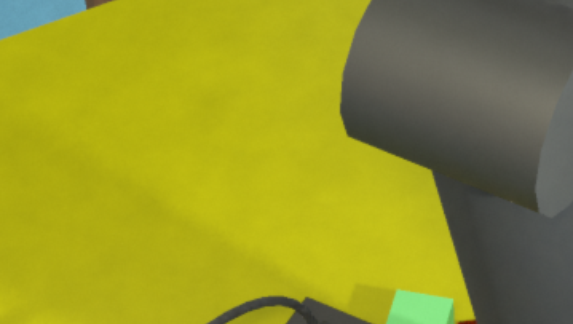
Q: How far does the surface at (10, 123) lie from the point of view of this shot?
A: Approx. 181.6 centimetres
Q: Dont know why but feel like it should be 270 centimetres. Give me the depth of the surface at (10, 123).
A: Approx. 181.6 centimetres
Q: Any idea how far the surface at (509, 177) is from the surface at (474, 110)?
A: Approx. 3.7 centimetres
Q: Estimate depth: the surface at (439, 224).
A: Approx. 168.8 centimetres
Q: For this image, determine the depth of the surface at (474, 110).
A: Approx. 92.1 centimetres
